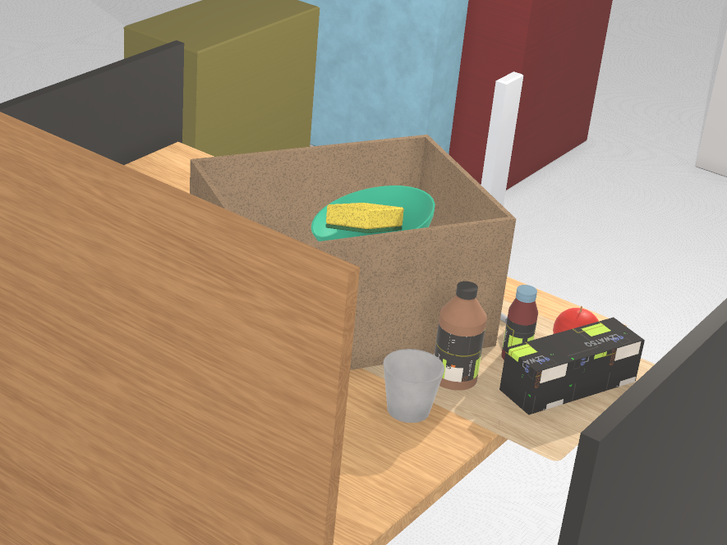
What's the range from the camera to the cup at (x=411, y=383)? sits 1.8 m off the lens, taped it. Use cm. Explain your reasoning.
Depth ≈ 180.0 cm, as given
There's nothing to calculate: the depth is 180.0 cm.
